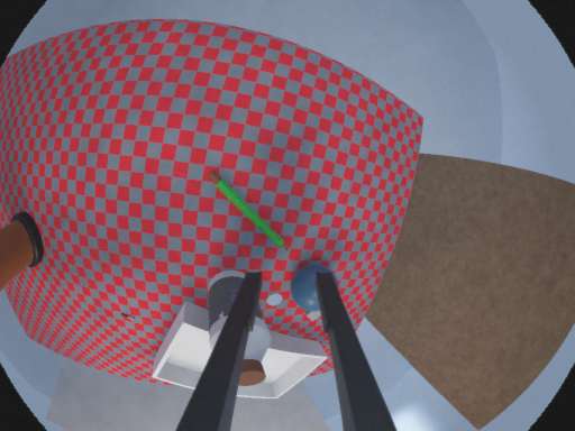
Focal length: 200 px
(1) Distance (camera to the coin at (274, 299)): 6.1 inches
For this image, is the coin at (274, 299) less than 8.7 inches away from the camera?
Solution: Yes
